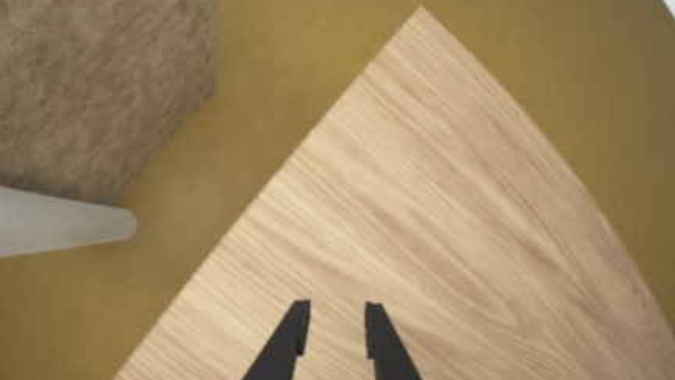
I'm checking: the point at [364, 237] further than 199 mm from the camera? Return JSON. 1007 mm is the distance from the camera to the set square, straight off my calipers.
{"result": true}
